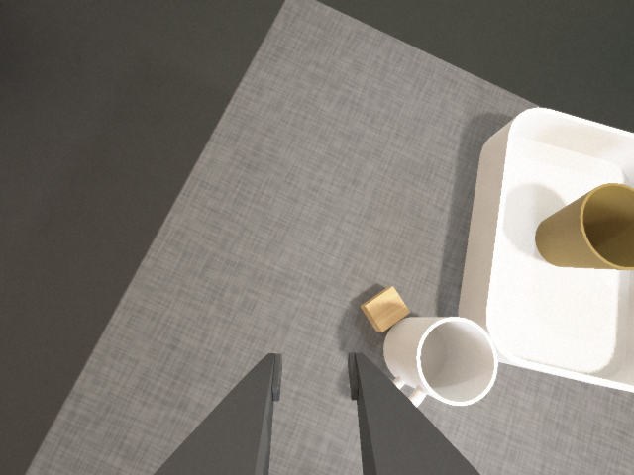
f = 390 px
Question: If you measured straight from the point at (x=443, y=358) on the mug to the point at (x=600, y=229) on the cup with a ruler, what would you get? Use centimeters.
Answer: 23.9 cm

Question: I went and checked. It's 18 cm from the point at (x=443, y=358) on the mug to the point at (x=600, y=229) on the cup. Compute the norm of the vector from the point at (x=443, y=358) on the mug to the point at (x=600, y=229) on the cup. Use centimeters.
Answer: 18 cm

